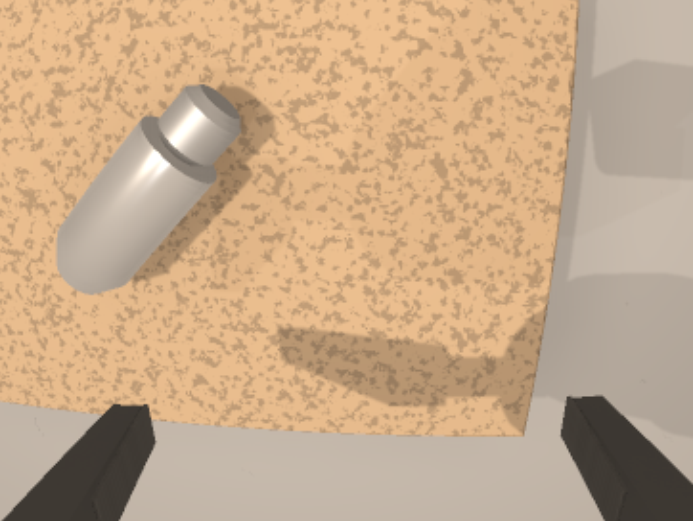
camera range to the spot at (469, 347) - 153 mm.
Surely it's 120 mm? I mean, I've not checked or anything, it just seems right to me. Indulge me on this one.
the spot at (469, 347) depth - 153 mm.
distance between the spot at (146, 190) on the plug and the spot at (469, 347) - 88 mm.
